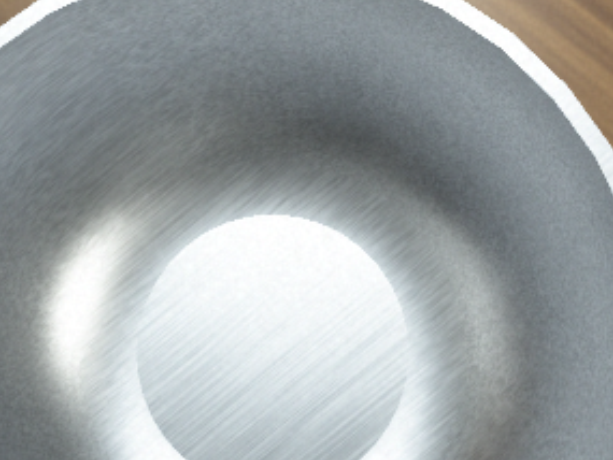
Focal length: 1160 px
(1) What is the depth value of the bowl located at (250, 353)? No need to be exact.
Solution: 23 cm.
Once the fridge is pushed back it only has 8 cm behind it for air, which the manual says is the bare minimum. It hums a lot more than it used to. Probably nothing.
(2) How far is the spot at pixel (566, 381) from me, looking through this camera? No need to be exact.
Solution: 21 cm.
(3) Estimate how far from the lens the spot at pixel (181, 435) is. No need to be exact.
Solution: 23 cm.
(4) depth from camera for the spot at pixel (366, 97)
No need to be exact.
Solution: 22 cm.
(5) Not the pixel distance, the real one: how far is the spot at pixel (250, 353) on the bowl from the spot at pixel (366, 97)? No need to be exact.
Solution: 6 cm.
